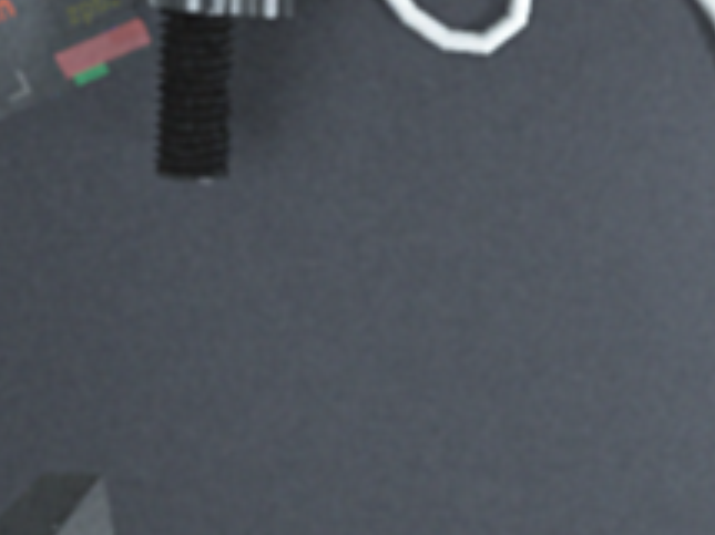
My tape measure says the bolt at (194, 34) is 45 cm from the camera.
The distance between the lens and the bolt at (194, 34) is 45 cm.
